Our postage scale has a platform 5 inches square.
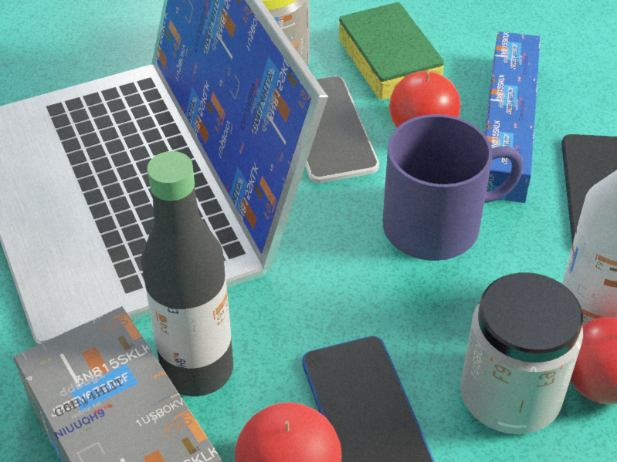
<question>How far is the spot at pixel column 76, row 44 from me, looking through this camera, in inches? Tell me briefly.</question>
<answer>It's roughly 46.2 inches from the lens.</answer>
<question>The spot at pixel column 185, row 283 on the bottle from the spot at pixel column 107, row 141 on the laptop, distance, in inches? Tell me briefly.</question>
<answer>My estimate is 13 inches.</answer>
